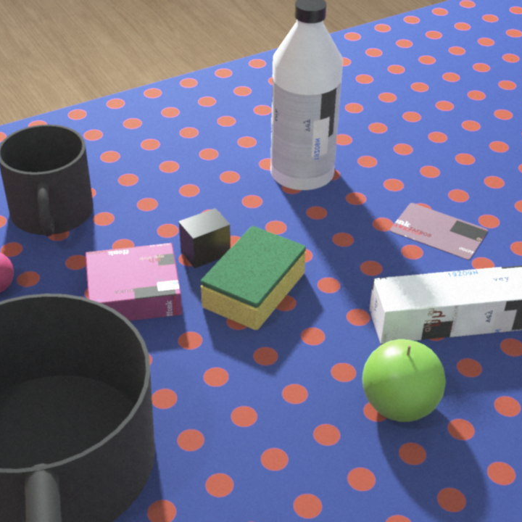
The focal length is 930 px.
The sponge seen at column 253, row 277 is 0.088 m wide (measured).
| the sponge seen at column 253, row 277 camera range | 1.117 m |
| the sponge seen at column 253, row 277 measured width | 0.088 m |
